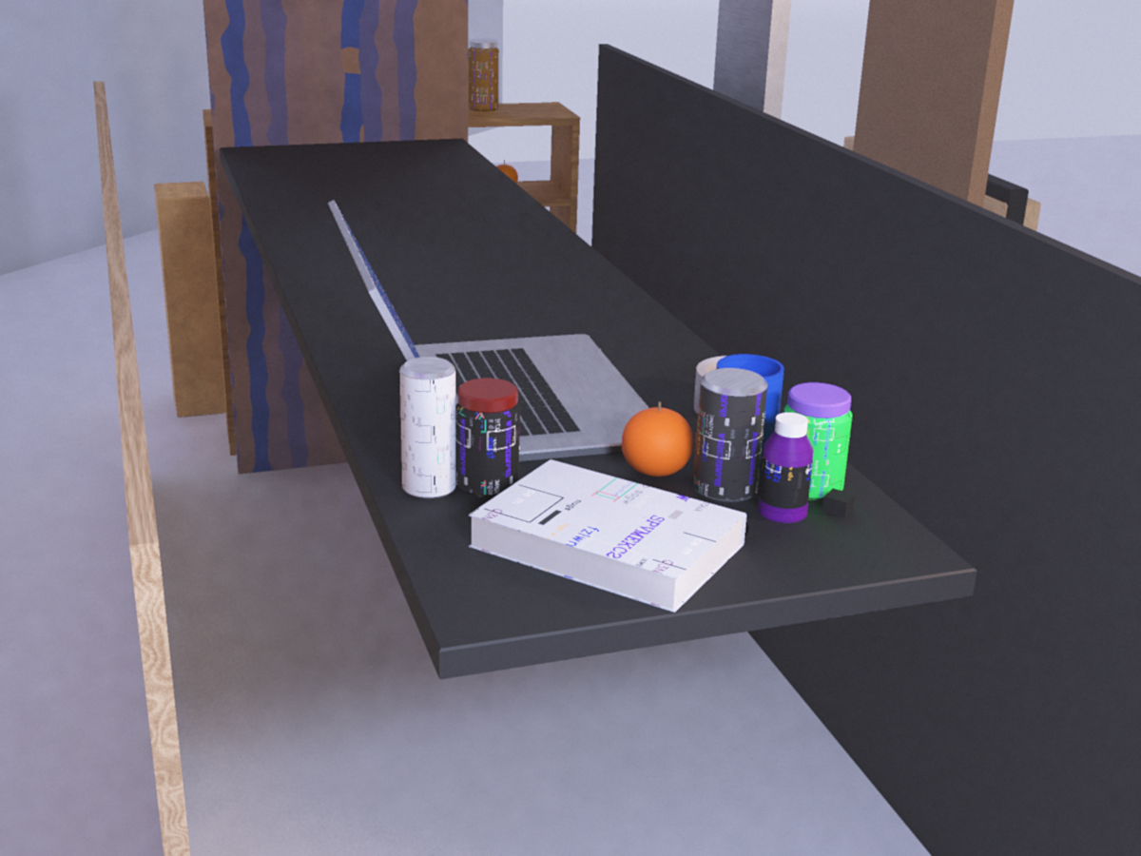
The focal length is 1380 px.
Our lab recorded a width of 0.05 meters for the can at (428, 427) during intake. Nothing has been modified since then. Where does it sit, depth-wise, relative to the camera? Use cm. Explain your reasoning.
Actual size ≈ 5.0 cm (from the question)
Opposite edges: (401, 428), (454, 428)
Size in the image = 454 − 401 = 53 px
Distance from the camera = focal length × actual size / size in the image = 1380 × 5.0 / 53 = 130.2 cm
